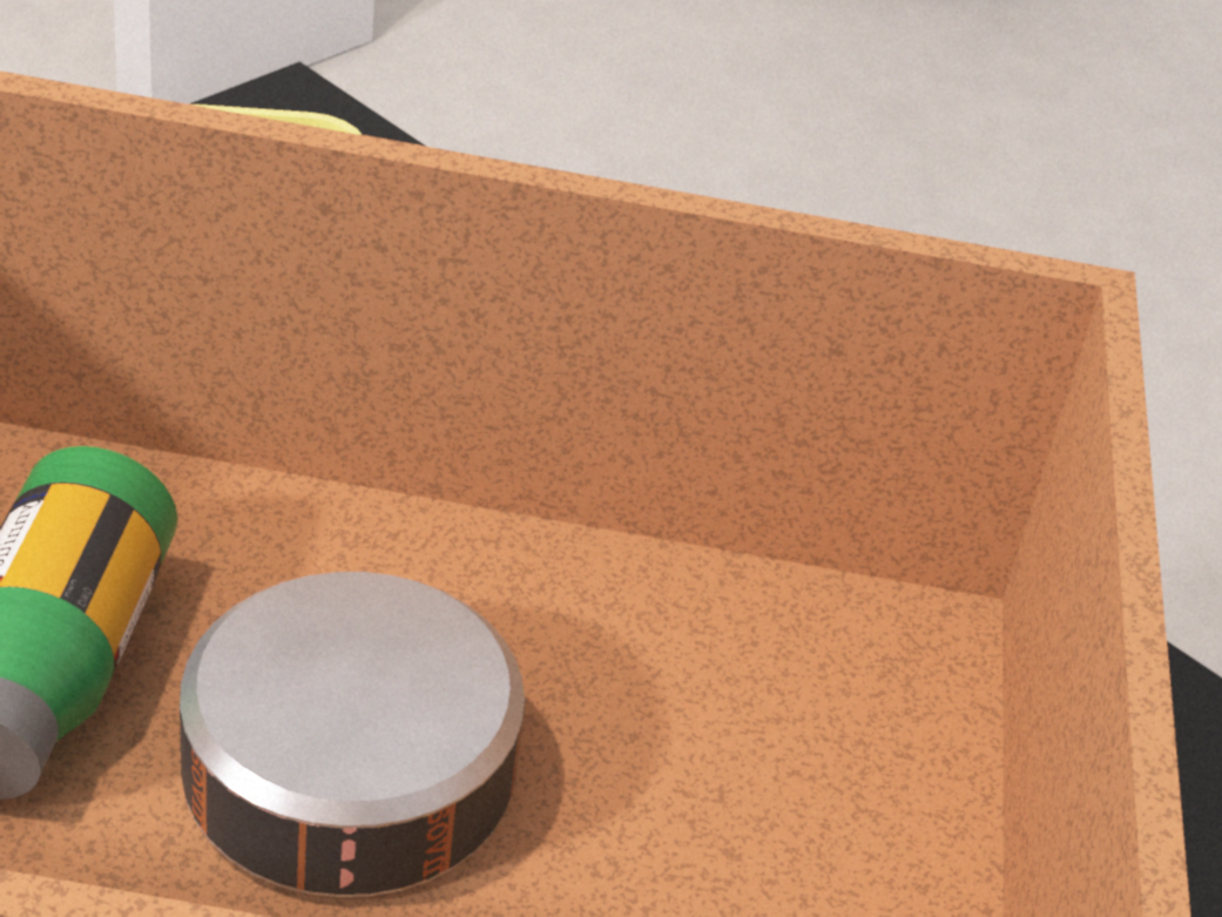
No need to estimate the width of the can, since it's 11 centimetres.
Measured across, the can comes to 11 centimetres.
